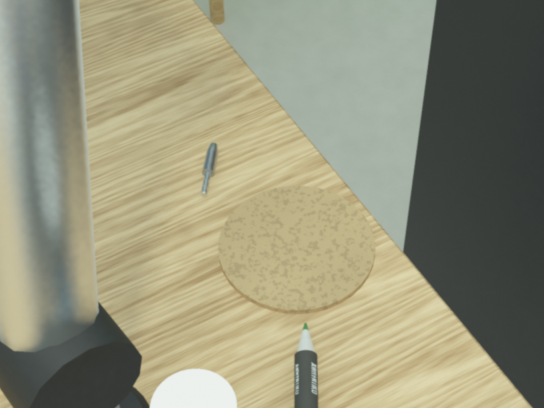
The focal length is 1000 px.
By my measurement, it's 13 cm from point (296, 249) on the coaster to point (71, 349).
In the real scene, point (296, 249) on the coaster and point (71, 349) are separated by 13 cm, point to point.
